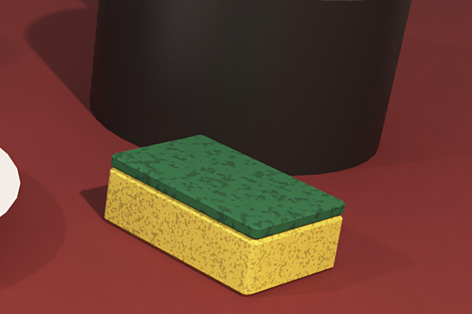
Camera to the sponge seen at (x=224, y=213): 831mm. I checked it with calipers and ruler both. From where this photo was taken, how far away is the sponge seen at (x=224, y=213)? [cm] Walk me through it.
Depth ~ 83.1 cm, as given
So the depth is 83.1 cm.
